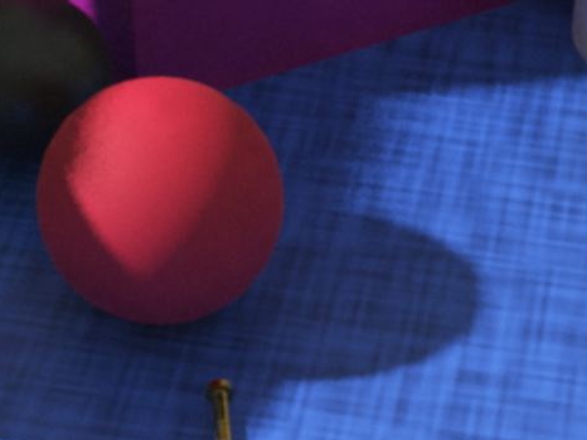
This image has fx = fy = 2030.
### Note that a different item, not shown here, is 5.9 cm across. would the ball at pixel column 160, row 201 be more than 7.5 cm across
no

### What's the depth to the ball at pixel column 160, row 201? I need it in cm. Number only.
51.8

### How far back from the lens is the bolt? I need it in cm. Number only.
53.6

